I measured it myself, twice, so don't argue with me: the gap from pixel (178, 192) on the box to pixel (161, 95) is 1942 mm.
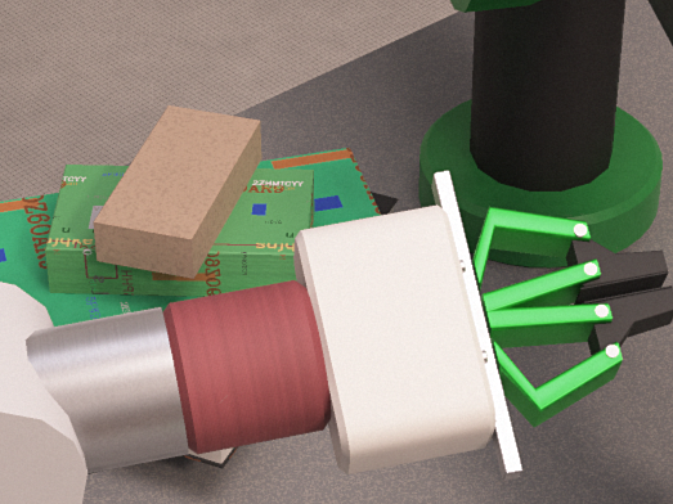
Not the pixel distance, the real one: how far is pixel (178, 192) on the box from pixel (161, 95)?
1942 mm.
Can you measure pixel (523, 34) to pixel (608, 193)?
114 mm.
